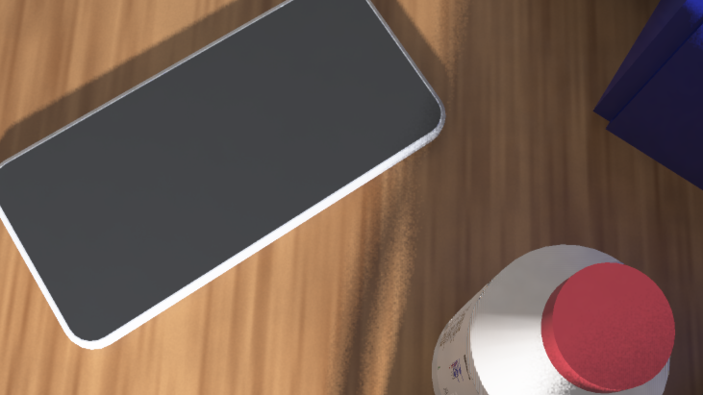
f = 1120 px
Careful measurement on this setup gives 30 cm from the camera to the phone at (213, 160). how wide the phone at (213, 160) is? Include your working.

Depth: about 30.0 cm, as given
Endpoints: (162, 71), (269, 243)
Size in the image = sqrt((269 - 162)^2 + (243 - 71)^2) = 203 px
True size = depth * size in the image / focal length = 30.0 * 203 / 1120 = 5.4 cm
